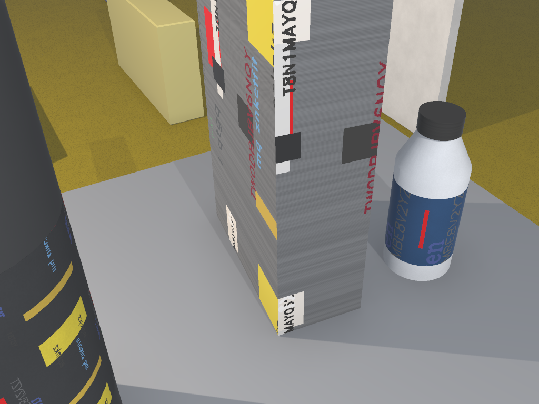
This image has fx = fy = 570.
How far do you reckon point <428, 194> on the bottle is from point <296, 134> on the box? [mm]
Roughly 122 mm
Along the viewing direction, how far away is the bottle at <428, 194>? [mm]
Roughly 371 mm
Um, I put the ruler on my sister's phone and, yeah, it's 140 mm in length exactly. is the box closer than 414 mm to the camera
Yes
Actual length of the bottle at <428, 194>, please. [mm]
Roughly 131 mm
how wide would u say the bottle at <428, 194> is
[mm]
Roughly 50 mm
